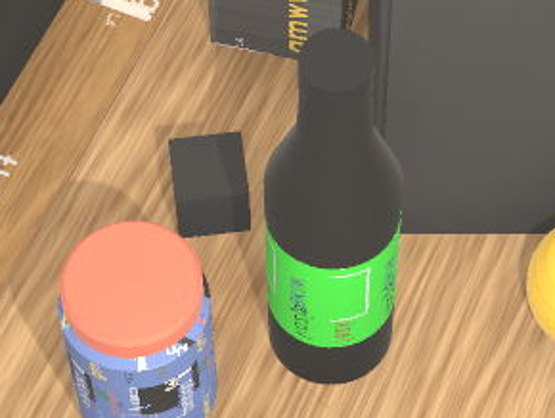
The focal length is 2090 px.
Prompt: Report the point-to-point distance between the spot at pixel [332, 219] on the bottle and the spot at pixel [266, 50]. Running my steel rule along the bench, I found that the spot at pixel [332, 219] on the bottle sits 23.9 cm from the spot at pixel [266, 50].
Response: 23.9 cm.

